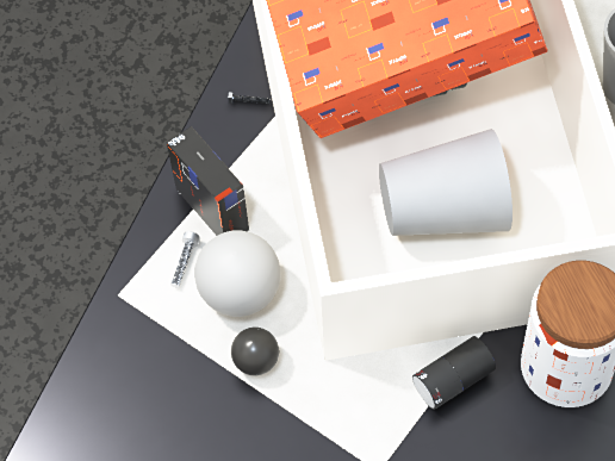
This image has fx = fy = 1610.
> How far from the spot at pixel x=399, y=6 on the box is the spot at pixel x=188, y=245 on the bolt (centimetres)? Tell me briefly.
It's about 27 centimeters.
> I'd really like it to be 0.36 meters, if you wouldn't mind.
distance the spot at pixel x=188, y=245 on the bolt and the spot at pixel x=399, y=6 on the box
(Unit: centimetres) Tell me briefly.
roughly 27 centimeters
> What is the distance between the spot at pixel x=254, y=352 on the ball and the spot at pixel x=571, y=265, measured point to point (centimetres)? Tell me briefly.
Approximately 26 centimeters.
